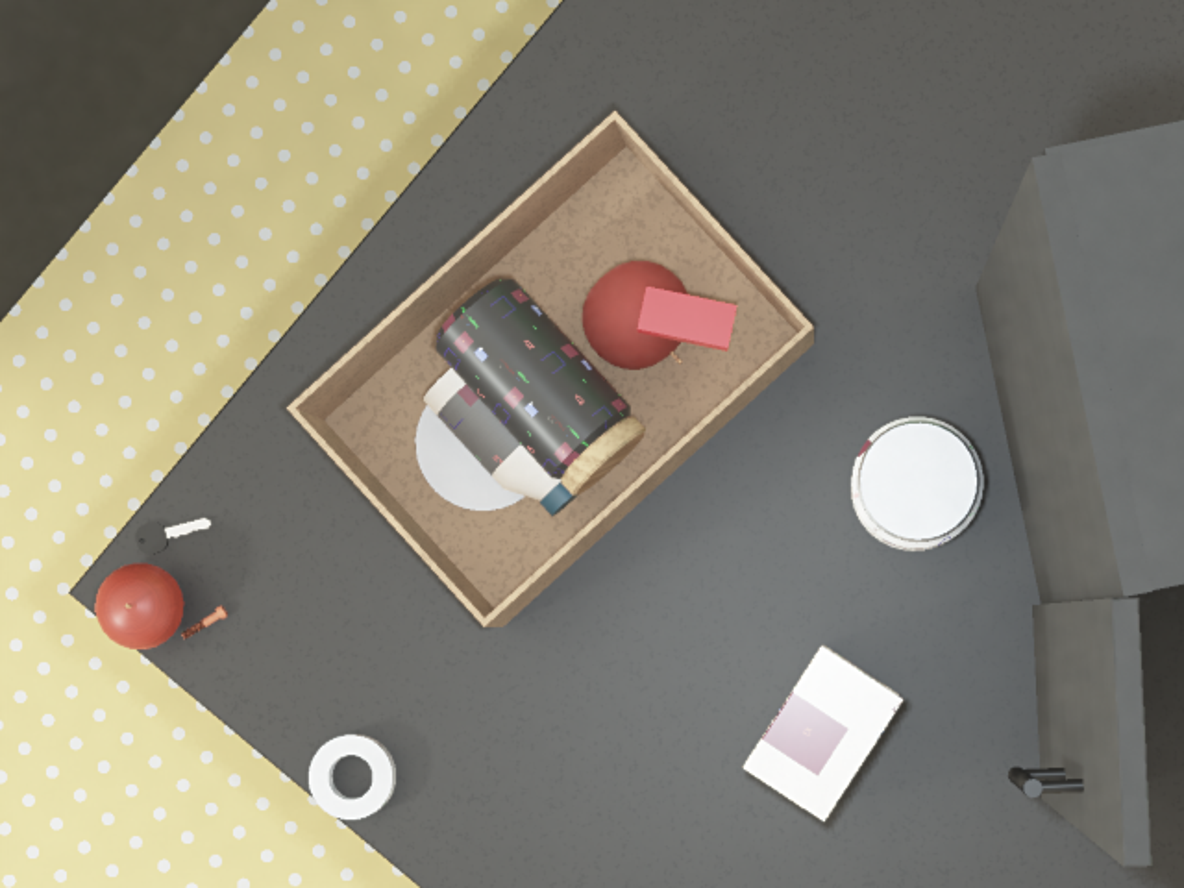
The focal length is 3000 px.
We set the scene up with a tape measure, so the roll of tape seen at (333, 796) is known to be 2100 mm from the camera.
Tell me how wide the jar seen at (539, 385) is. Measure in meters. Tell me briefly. 0.07 meters wide.
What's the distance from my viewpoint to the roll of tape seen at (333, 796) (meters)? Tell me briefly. 2.1 meters.
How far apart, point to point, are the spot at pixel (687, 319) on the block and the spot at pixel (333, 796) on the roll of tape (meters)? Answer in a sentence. It comes to 0.42 meters.
